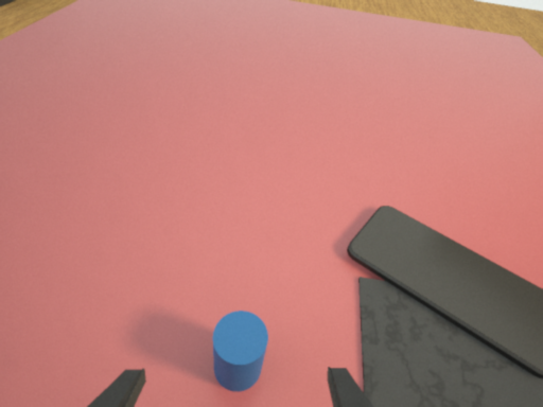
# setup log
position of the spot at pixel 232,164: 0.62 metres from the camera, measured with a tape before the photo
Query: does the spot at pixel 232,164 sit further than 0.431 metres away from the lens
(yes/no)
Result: yes
